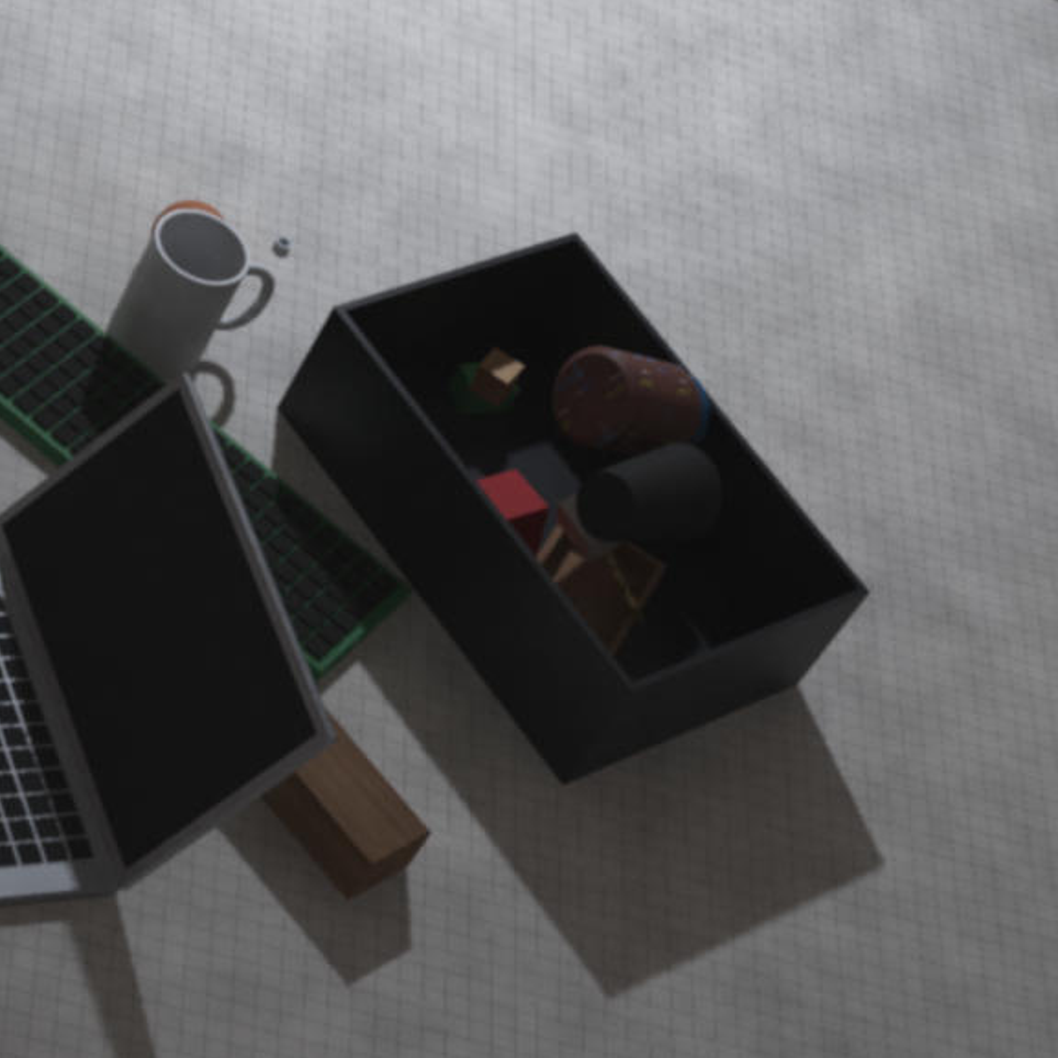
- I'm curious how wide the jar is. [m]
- about 0.07 meters
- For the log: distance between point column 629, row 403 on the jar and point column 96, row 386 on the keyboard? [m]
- about 0.4 meters
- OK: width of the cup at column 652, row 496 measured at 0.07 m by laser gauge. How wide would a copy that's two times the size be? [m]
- 0.14 meters
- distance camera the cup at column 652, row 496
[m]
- about 2.89 meters
